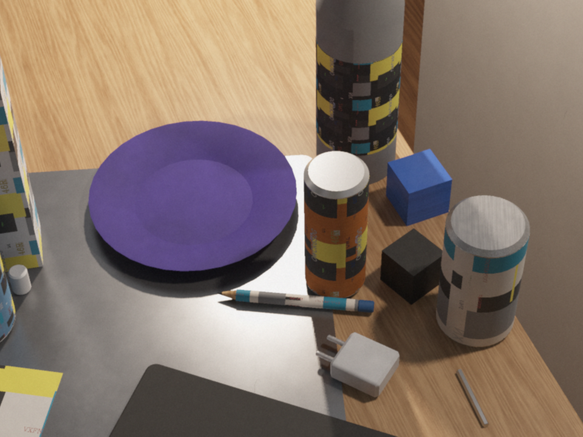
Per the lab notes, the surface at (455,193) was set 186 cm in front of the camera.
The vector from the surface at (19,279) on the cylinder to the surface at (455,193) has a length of 89 cm.
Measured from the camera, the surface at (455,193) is 186 cm away.
